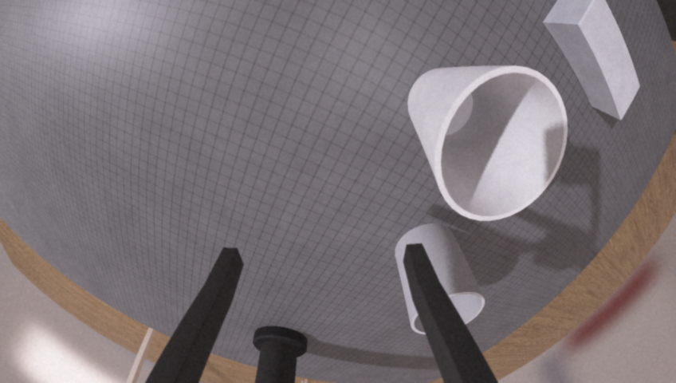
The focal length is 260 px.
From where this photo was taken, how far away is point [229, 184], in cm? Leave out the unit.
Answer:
22.9
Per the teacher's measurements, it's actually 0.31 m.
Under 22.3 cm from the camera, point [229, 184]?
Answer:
nope
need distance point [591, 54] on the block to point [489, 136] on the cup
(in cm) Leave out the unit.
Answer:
17.1
